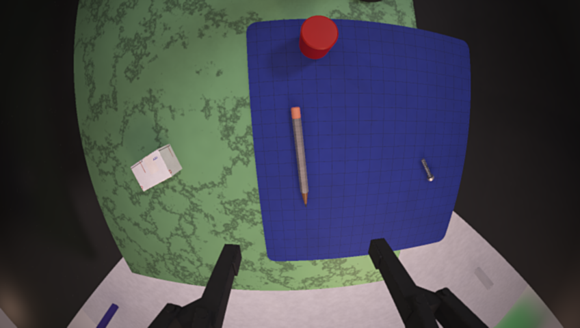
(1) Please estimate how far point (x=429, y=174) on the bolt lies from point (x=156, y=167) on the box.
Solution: My estimate is 39.6 cm.
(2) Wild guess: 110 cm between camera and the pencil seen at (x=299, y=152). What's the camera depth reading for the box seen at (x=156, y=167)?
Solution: I'd say 25.7 cm.
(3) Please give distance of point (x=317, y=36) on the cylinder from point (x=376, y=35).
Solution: ~10.7 cm
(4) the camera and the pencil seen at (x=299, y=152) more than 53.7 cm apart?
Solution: No
